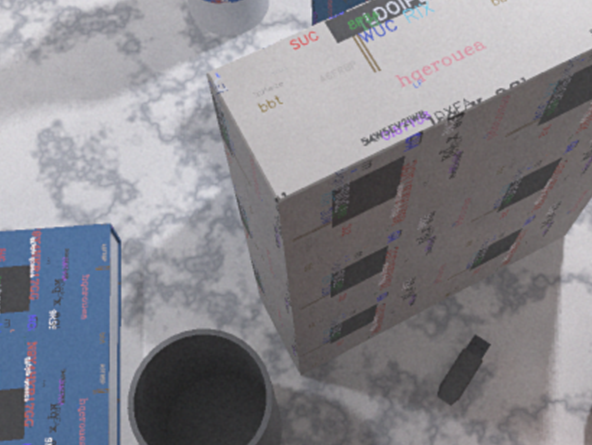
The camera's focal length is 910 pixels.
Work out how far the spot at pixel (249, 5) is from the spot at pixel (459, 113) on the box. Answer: Approximately 14 in
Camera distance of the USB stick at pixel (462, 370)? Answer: Approximately 22 in
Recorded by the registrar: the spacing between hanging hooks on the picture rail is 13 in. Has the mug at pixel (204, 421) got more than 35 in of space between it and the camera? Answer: No
